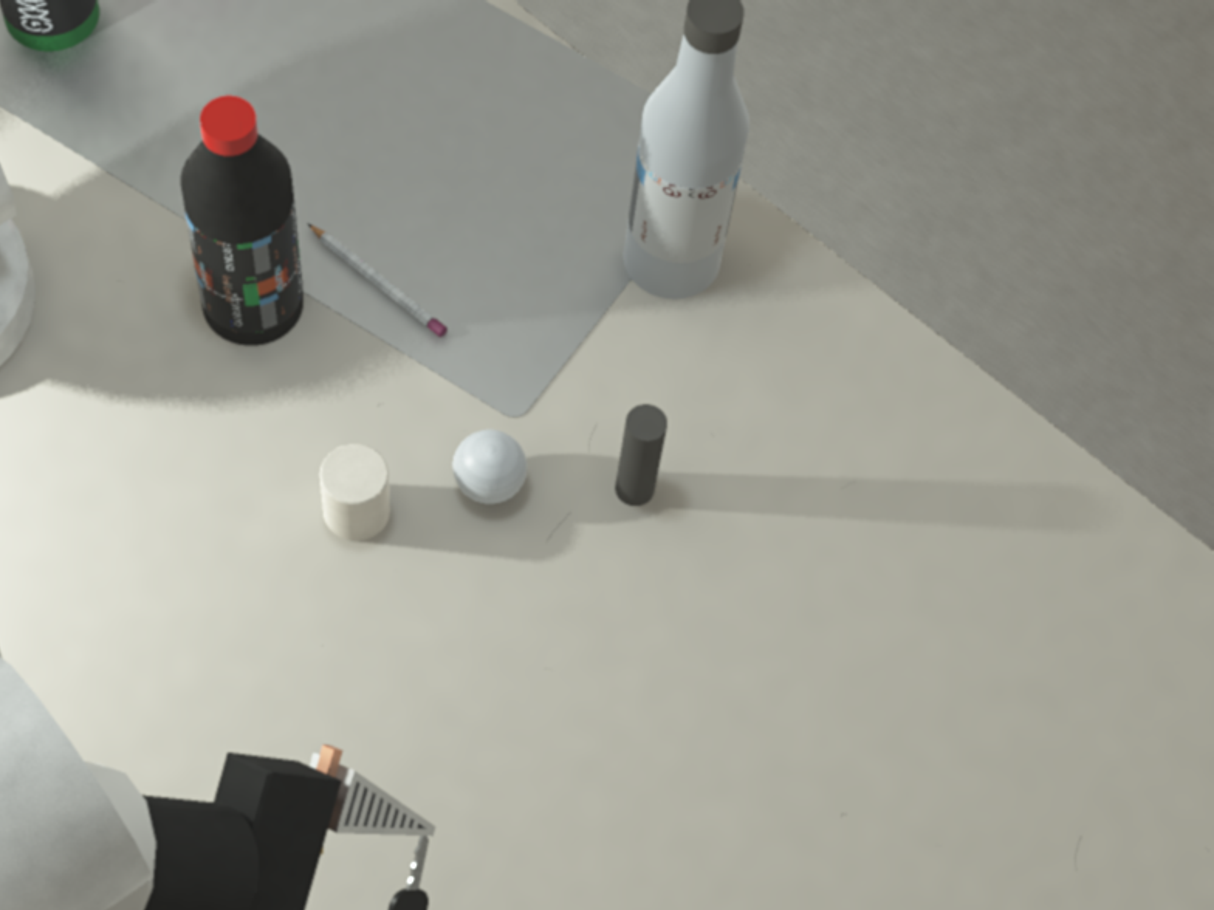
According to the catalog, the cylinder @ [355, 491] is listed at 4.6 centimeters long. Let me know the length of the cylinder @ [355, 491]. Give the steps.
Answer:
True size ≈ 4.6 cm, as given
So the length is 4.6 cm.
